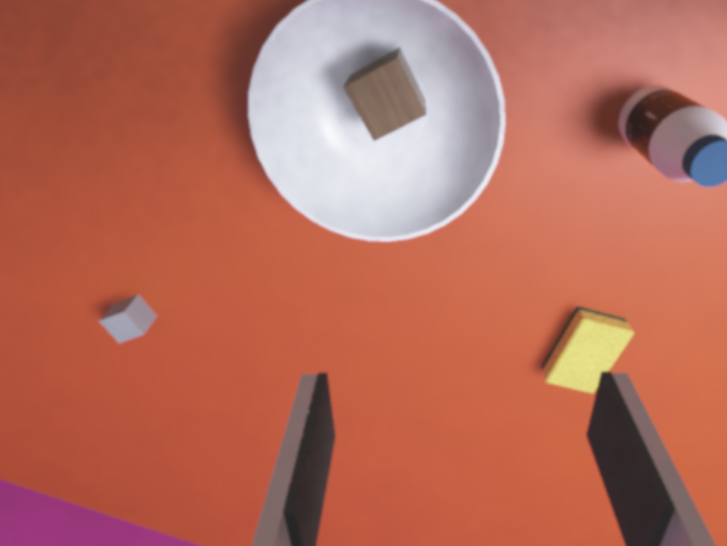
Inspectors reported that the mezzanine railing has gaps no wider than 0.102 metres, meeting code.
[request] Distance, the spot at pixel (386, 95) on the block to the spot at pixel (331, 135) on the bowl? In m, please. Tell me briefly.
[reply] Roughly 0.076 metres.
